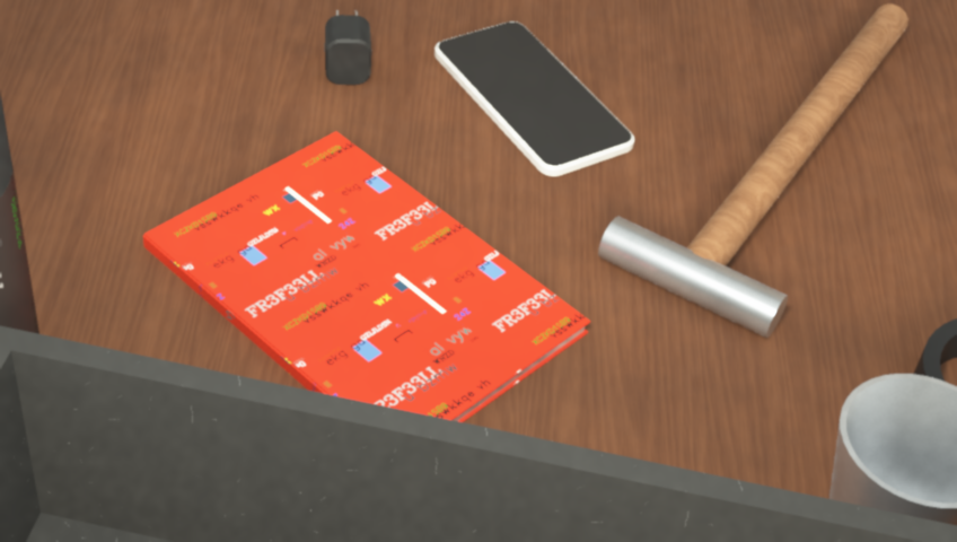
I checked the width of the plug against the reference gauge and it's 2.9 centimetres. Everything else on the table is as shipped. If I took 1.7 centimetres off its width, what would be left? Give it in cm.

1.2 centimetres

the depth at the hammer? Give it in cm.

93.4 centimetres

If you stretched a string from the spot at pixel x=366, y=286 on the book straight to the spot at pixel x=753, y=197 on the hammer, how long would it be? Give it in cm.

24.4 centimetres

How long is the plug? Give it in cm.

4.5 centimetres

